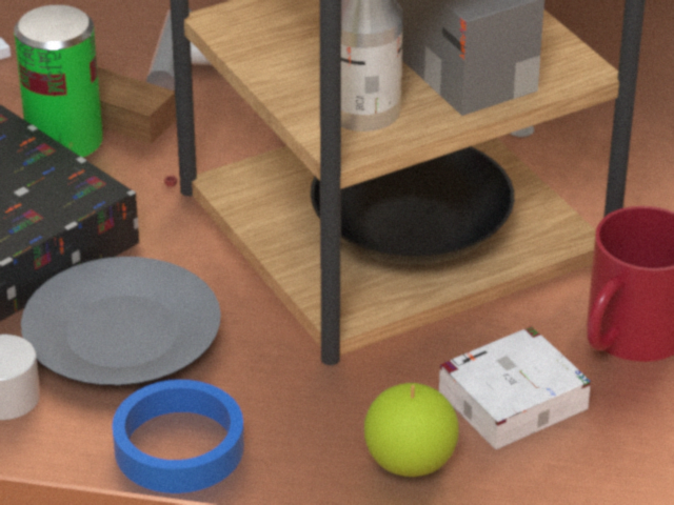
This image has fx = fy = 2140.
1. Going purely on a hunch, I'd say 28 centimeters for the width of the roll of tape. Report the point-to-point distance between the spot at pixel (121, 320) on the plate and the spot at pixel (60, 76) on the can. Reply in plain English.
The spot at pixel (121, 320) on the plate and the spot at pixel (60, 76) on the can are 24 centimeters apart.
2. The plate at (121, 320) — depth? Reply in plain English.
The plate at (121, 320) is at a depth of 165 centimeters.
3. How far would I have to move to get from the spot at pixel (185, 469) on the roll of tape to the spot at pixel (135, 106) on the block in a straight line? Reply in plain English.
The 3D distance between the spot at pixel (185, 469) on the roll of tape and the spot at pixel (135, 106) on the block comes to 45 centimeters.
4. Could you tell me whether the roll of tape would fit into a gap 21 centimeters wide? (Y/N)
Y
